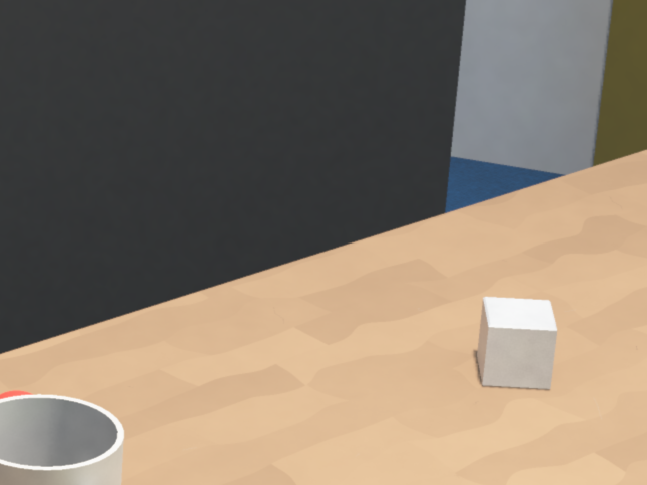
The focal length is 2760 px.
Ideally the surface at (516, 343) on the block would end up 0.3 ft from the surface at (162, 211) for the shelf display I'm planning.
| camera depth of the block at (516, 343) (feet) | 5.5 |
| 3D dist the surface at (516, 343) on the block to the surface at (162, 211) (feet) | 2.1 |
